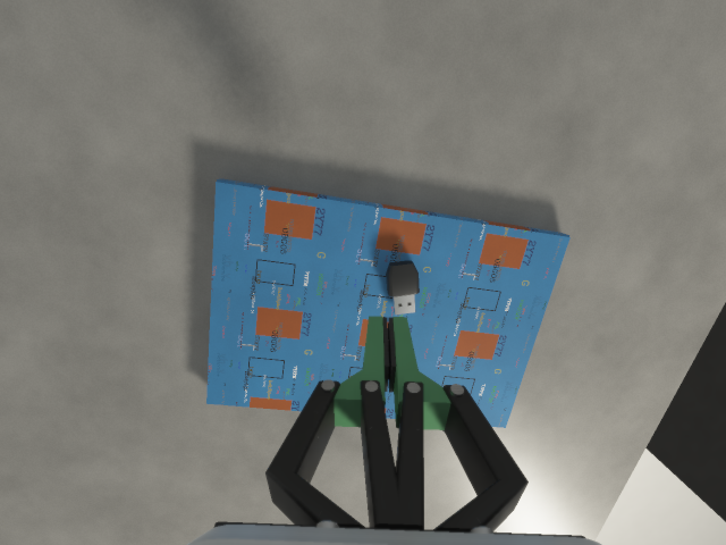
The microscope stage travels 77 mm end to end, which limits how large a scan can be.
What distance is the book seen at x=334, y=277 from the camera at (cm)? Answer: 19.9 centimeters
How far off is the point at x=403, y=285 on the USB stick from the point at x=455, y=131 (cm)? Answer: 8.7 centimeters
